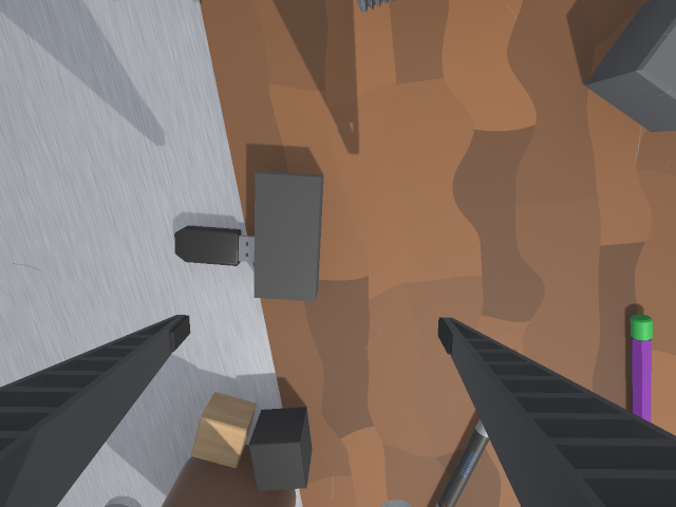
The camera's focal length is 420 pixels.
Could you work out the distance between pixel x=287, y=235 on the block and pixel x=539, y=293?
That's roughly 0.143 metres.
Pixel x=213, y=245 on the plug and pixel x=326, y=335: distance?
I get 0.082 metres.
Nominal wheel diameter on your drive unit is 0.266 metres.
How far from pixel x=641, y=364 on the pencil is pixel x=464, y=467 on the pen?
About 0.116 metres, straight-line.
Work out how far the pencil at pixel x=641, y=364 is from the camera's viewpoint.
That's 0.235 metres.
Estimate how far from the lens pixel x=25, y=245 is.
Maybe 0.245 metres.
